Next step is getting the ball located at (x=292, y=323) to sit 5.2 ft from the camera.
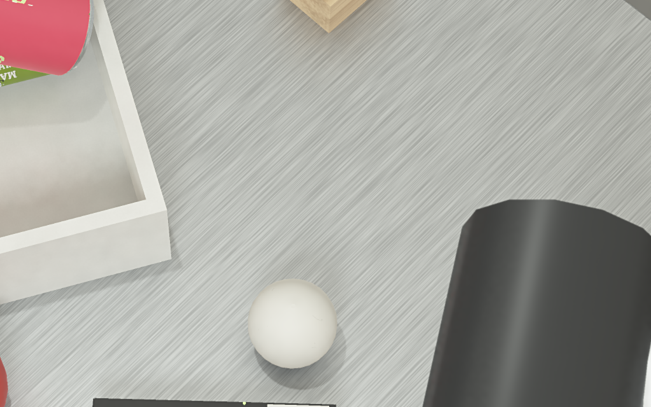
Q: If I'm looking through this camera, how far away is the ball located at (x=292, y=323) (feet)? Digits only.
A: 4.1
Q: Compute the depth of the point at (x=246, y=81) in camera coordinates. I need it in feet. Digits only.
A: 4.5
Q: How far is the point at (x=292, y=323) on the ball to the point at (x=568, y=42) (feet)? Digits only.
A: 1
